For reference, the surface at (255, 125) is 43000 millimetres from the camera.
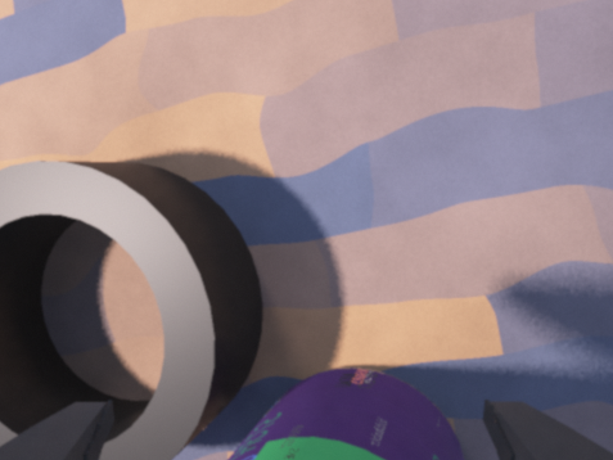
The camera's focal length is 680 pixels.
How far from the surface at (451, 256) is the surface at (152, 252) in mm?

98 millimetres.

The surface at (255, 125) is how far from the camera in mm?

That 43000 millimetres doesn't fit this picture. I'd estimate 238 millimetres.

